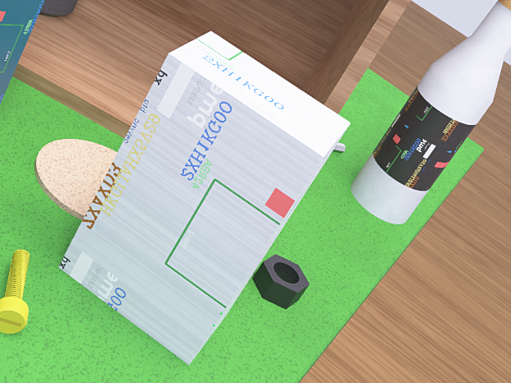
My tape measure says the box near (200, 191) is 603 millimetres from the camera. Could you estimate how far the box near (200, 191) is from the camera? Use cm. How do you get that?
Distance ≈ 60.3 cm (from the question)
So the depth is 60.3 cm.
